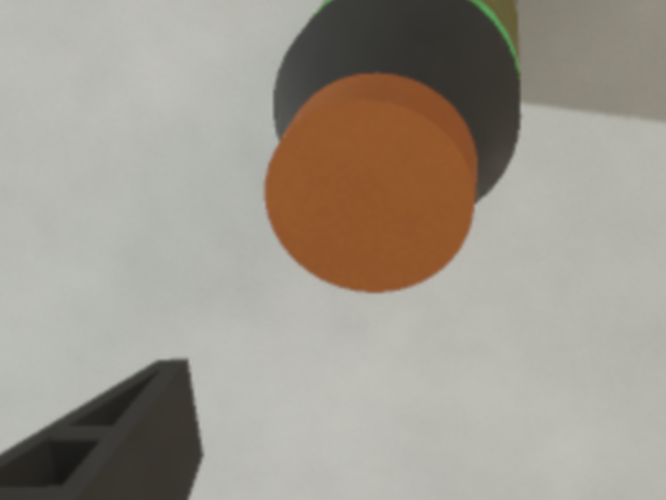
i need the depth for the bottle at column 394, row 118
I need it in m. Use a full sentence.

The distance from the camera to the bottle at column 394, row 118 is 0.137 m.

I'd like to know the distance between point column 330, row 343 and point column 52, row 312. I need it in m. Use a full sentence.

The direct distance between point column 330, row 343 and point column 52, row 312 works out to 0.081 m.

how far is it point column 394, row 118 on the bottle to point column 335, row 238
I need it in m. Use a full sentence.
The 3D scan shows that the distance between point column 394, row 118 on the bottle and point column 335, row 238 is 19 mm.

Measured in 3D, the distance from point column 394, row 118 on the bottle to point column 335, row 238 is 0.019 m.

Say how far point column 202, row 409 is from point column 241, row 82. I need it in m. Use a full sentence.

A string stretched from point column 202, row 409 to point column 241, row 82 would measure 0.097 m.

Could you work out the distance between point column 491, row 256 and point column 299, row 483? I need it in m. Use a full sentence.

Point column 491, row 256 and point column 299, row 483 are 0.092 m apart.

